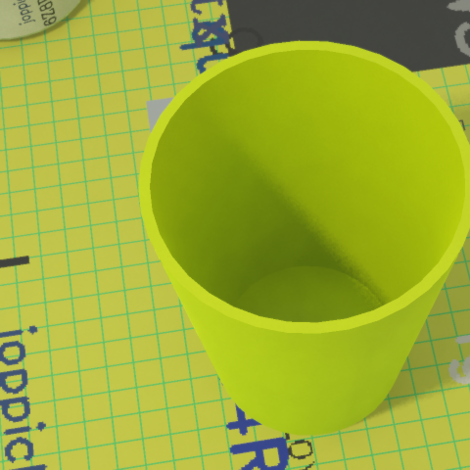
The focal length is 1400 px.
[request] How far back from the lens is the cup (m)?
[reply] Around 0.456 m
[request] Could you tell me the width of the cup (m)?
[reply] Around 0.086 m
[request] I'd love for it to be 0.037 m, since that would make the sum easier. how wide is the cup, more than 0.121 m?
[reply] No
